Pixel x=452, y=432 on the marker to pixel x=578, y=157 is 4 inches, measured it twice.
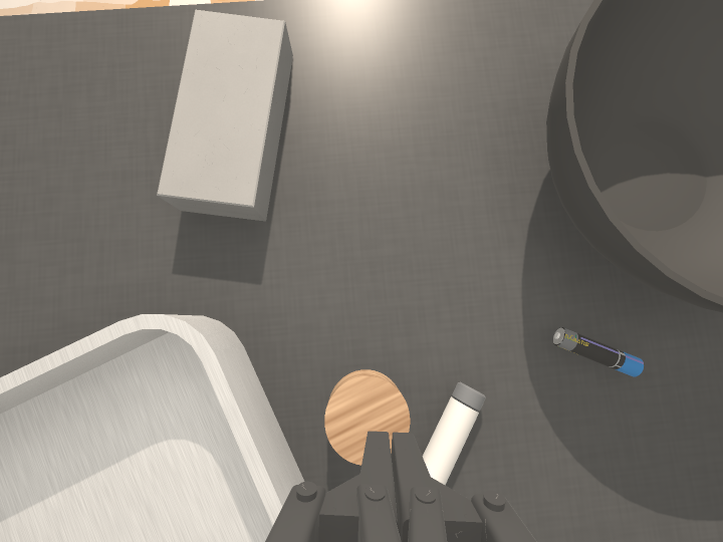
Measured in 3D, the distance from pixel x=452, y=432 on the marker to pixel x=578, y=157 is 4 inches.
